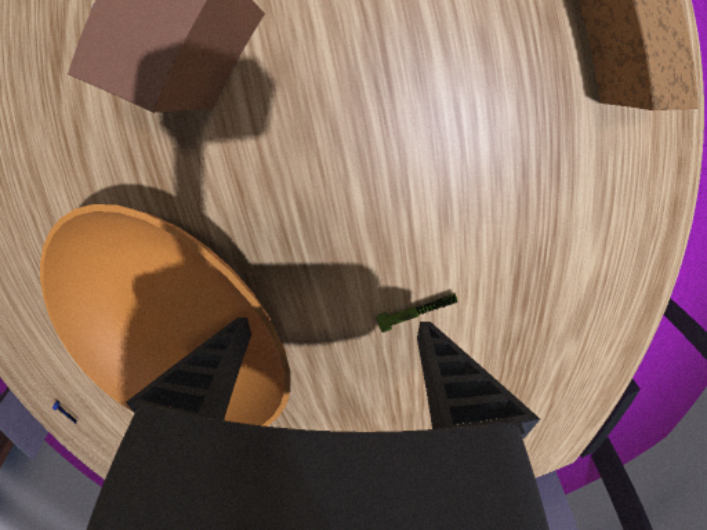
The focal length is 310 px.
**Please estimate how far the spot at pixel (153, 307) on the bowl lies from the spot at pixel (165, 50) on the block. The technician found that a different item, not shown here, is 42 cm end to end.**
14.3 cm.

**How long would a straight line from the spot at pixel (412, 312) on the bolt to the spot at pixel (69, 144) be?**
21.4 cm.

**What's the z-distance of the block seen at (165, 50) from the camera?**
6 cm.

